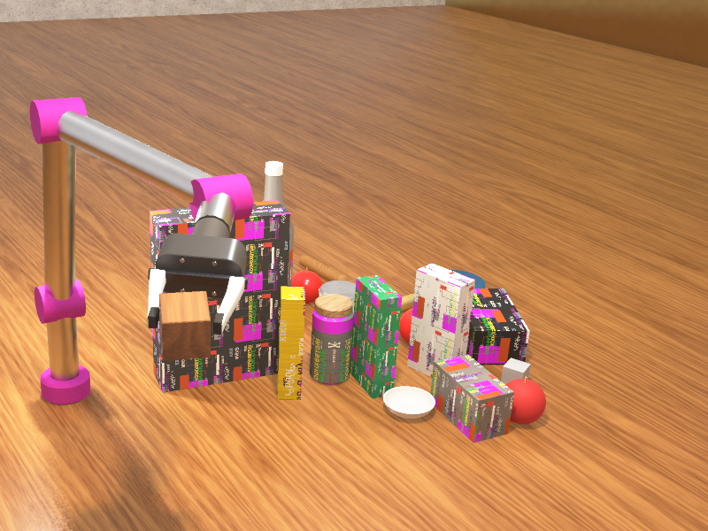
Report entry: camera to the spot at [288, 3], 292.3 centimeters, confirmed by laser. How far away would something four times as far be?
1169.2 centimeters
